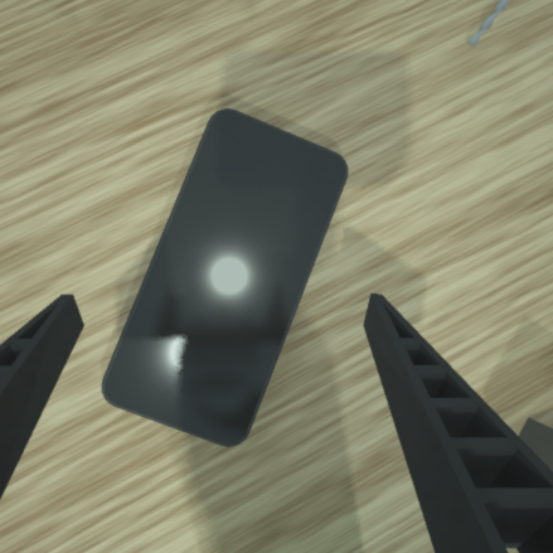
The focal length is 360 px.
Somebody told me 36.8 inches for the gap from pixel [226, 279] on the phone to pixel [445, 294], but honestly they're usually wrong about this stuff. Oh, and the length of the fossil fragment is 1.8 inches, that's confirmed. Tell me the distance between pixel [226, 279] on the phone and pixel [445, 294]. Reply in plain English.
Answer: That's roughly 4.7 inches.
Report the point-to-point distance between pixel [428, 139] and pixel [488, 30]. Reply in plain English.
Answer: About 2.8 inches apart.
